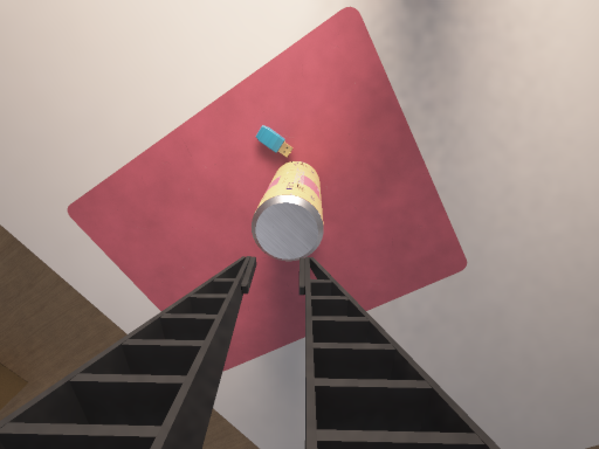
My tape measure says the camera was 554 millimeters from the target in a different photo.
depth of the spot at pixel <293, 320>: 405 millimeters
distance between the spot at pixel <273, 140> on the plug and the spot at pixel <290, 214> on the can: 132 millimeters
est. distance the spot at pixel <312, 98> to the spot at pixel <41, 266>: 1583 millimeters
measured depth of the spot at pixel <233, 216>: 345 millimeters
